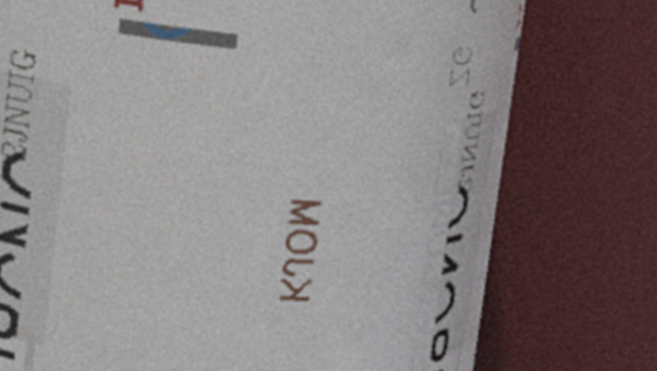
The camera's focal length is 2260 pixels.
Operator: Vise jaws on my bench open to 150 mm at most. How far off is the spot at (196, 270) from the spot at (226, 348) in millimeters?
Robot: 9 mm
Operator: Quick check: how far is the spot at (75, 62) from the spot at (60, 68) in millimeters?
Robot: 2 mm
